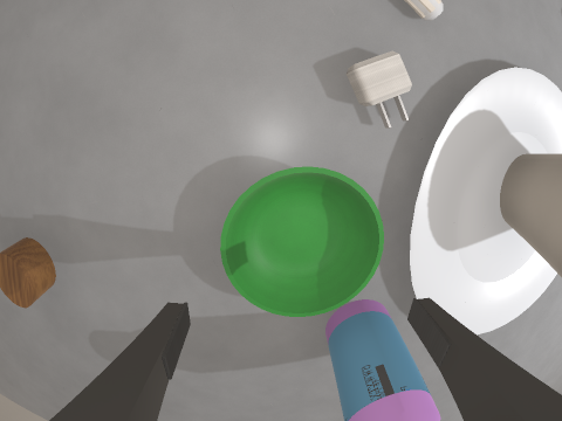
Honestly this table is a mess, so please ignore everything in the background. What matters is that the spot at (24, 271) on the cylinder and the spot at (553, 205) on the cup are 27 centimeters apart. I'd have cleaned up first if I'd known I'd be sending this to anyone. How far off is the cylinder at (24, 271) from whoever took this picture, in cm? 11.1
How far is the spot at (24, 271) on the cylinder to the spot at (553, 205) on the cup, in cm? 27
